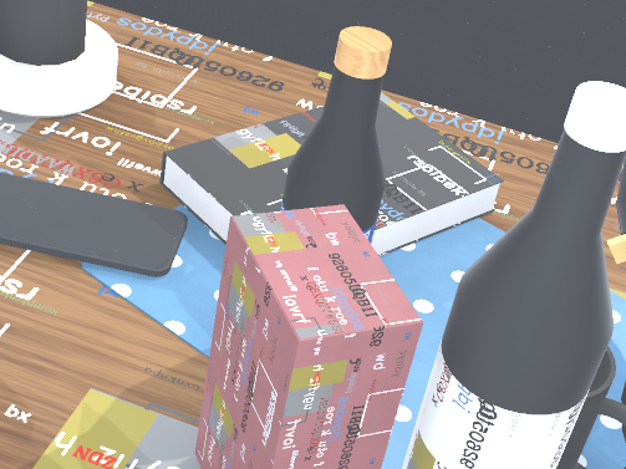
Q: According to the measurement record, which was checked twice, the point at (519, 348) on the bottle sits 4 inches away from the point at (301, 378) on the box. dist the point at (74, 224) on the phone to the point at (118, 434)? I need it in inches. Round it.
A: 8 inches.
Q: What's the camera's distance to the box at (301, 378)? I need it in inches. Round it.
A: 22 inches.
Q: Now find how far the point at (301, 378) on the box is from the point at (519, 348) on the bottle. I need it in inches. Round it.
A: 4 inches.
